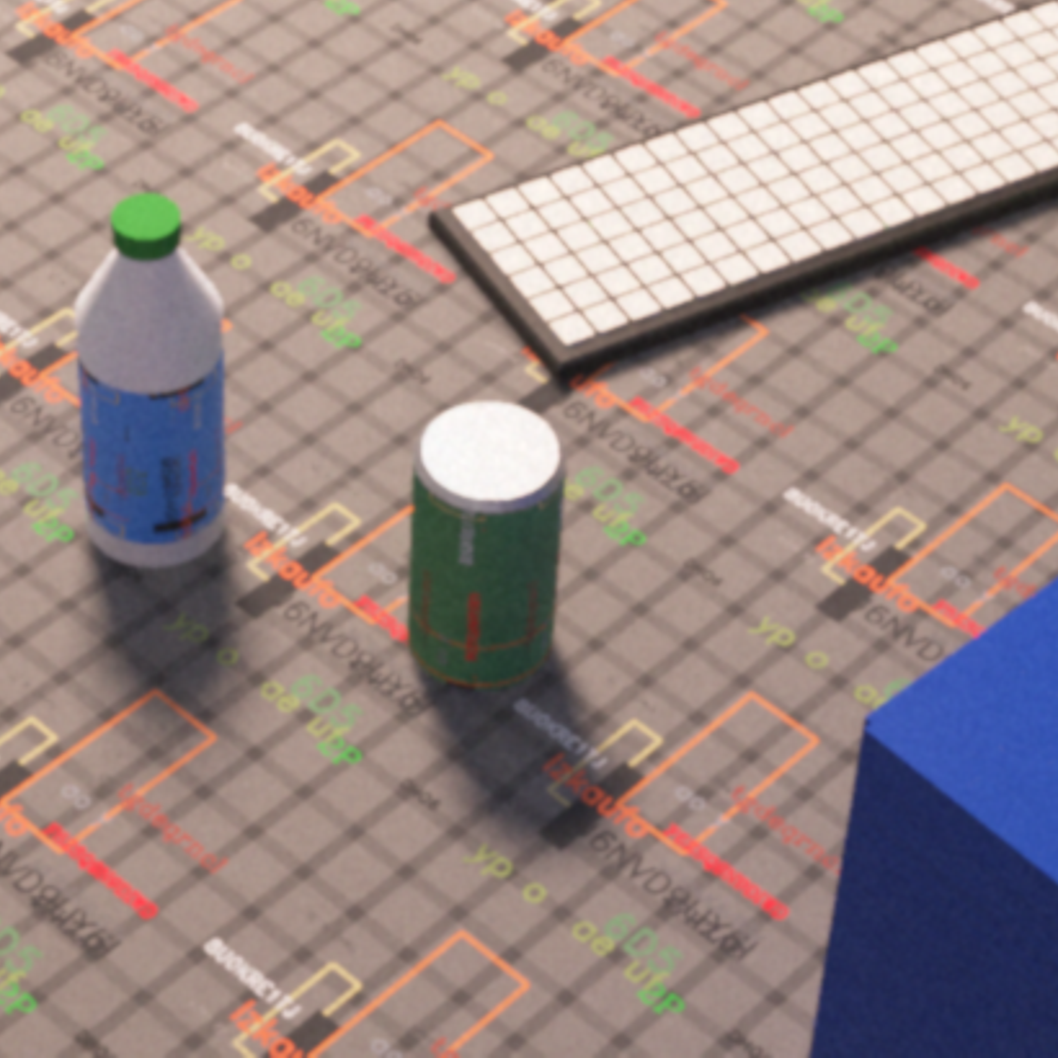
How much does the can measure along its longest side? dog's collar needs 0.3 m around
0.13 m
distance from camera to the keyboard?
1.85 m
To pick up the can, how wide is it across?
0.06 m
